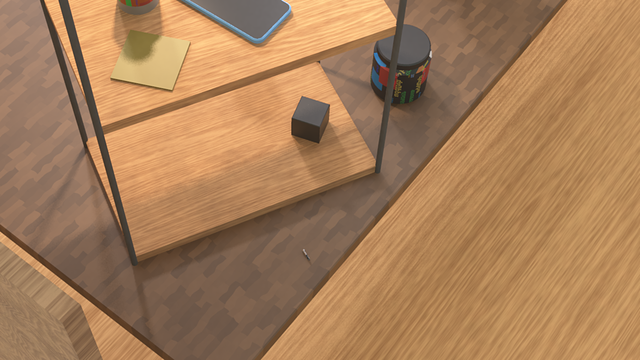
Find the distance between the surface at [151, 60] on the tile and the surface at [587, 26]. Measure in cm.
180.8 centimetres

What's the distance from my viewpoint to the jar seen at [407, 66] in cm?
150.1 centimetres

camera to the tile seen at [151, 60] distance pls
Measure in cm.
118.6 centimetres

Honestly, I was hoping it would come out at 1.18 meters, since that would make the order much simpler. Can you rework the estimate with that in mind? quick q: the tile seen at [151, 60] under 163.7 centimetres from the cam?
yes

